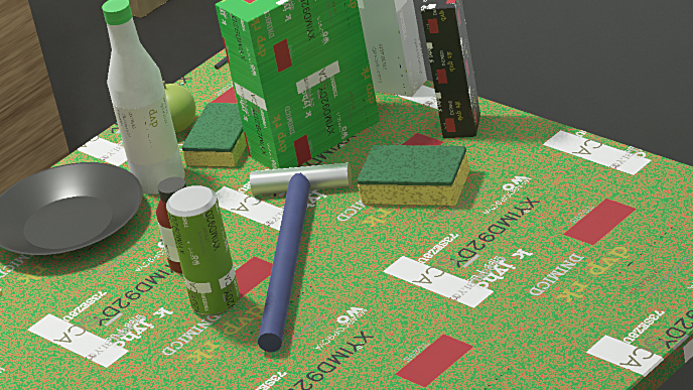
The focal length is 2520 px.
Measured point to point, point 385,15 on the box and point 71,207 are 42 cm apart.
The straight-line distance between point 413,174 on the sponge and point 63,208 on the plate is 41 cm.
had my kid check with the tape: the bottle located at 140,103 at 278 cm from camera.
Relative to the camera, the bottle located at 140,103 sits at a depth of 278 cm.
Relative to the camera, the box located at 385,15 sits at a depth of 287 cm.
